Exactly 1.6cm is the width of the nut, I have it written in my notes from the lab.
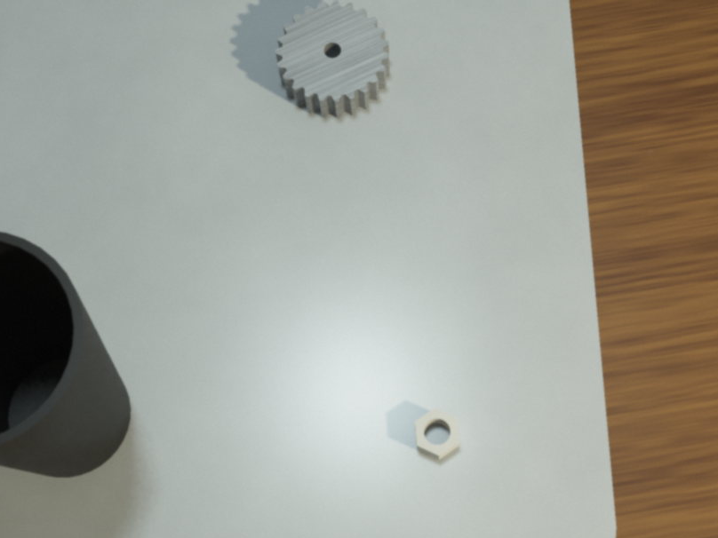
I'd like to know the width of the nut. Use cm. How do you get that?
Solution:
Real size ≈ 1.6 cm, as given
So the width is 1.6 cm.
